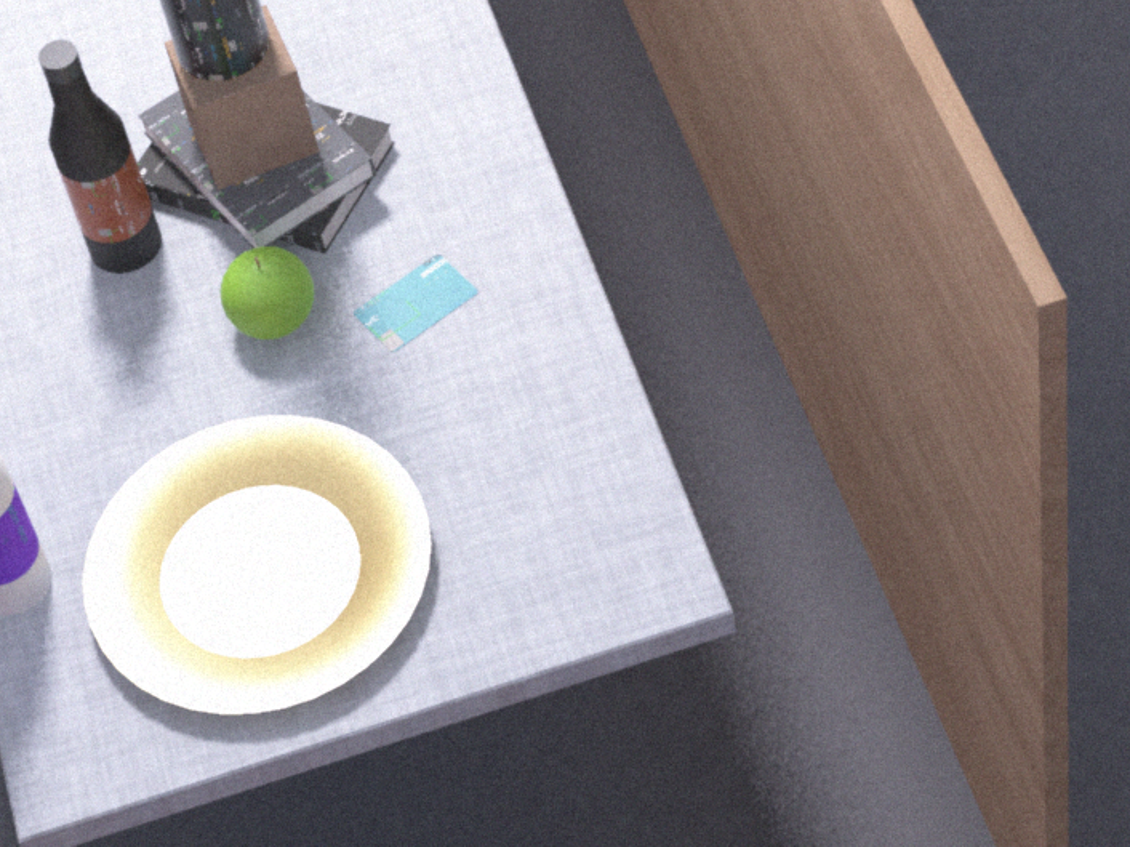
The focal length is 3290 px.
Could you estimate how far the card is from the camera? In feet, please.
about 8.5 ft
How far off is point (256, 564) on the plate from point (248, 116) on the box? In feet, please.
about 1.2 ft
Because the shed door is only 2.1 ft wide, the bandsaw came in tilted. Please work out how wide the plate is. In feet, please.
about 0.8 ft
